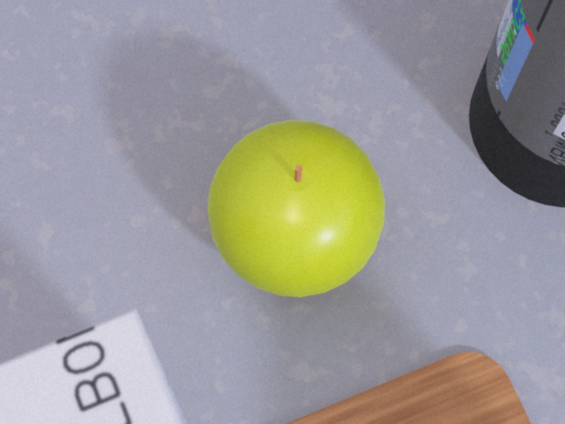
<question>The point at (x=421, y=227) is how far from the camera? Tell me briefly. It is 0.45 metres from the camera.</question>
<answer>Based on your figure, 0.45 metres.</answer>
